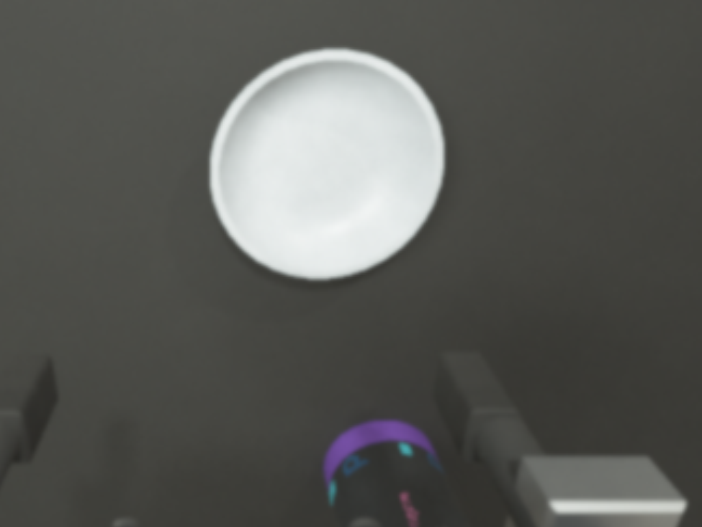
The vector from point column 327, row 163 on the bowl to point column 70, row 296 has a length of 13.5 cm.
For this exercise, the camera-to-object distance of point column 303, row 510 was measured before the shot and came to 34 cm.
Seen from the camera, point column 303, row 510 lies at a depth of 34 cm.
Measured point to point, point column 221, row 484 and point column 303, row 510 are 5.1 cm apart.
